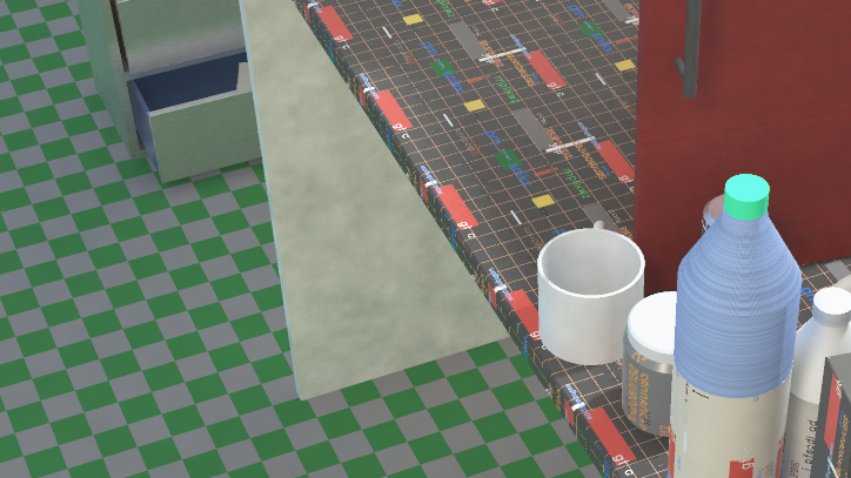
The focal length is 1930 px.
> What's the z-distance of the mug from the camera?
1.67 meters
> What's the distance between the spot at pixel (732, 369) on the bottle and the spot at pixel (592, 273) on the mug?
0.34 meters
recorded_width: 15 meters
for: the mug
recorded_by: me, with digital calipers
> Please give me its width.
15 meters can't be right. It looks like about 0.09 meters.
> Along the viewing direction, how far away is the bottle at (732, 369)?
1.37 meters
